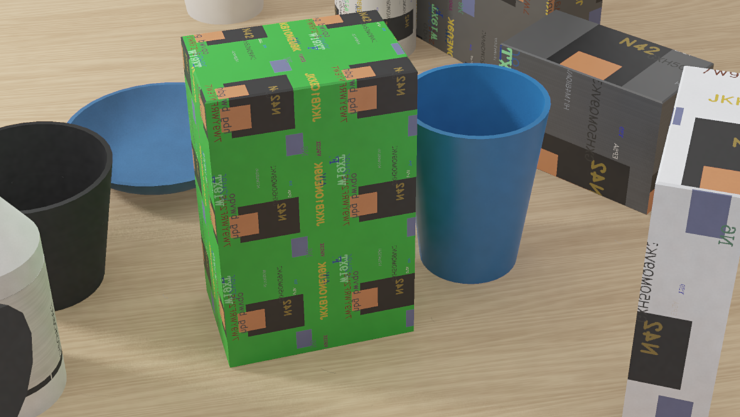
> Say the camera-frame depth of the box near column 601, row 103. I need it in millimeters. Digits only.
756
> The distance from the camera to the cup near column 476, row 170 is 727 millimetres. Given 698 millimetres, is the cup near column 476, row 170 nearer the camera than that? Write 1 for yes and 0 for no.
0
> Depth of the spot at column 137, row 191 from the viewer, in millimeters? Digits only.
838
